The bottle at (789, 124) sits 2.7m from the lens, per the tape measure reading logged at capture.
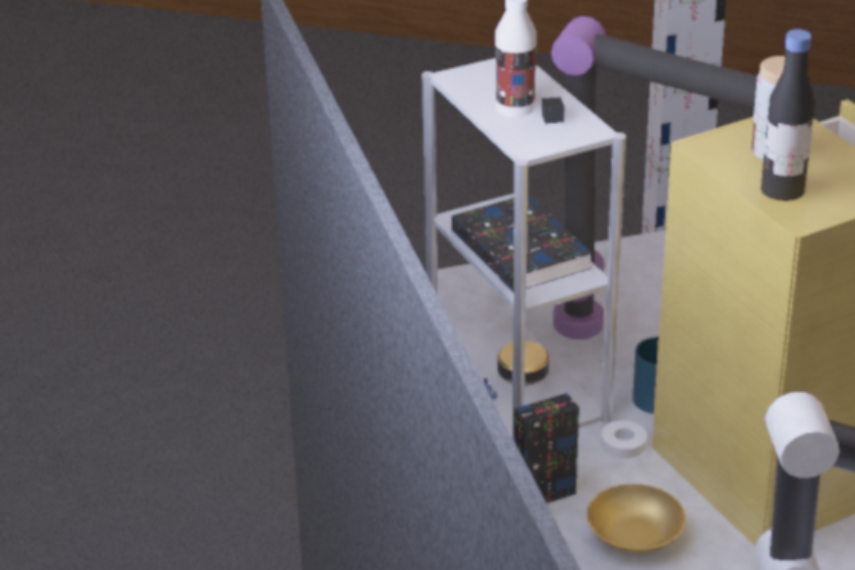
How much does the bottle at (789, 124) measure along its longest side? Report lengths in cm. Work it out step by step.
Depth = 270.0 cm, as given
Edges: (782, 201), (799, 30)
Size in the image = √((799 - 782)² + (201 - 30)²) = 172 px
Focal length ≈ 1890 px
Real size = depth × size in the image / focal length = 270.0 × 172 / 1890 = 24.6 cm
